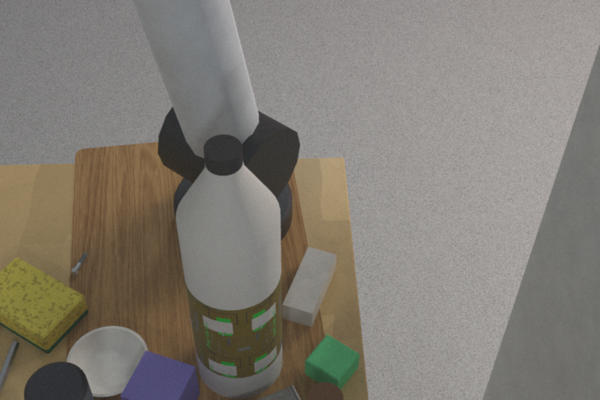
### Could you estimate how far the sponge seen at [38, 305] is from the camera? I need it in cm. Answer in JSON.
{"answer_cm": 91.2}

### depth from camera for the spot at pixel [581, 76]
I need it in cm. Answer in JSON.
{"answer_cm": 231.9}

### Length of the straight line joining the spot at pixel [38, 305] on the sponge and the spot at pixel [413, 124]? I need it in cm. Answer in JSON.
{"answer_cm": 142.8}

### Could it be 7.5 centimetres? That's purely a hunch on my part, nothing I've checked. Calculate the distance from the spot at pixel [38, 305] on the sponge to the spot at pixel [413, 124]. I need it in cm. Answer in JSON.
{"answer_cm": 142.8}

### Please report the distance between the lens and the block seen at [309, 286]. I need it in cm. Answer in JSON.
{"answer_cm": 93.8}

